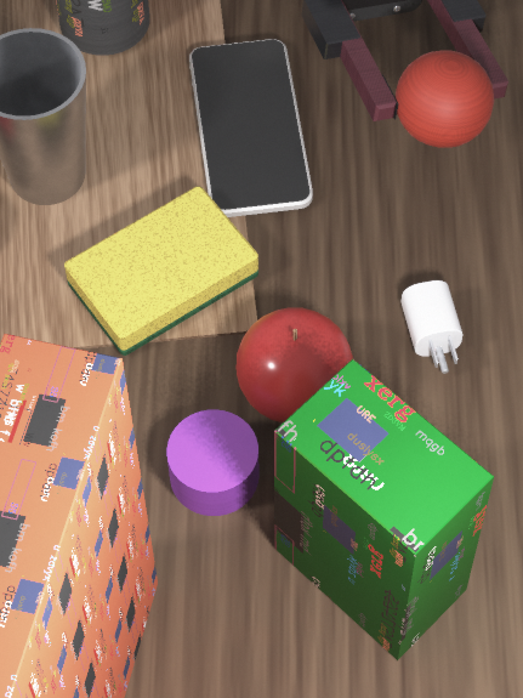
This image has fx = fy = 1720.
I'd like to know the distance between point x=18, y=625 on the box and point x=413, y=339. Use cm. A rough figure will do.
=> ~44 cm.
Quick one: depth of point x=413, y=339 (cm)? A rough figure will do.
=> ~110 cm.
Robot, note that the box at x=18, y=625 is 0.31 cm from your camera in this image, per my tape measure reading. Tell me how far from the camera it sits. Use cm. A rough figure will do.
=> It looks closer to 74 cm, so I'd double-check that 0.31 cm.
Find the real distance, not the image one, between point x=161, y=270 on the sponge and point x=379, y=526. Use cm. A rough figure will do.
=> ~30 cm.
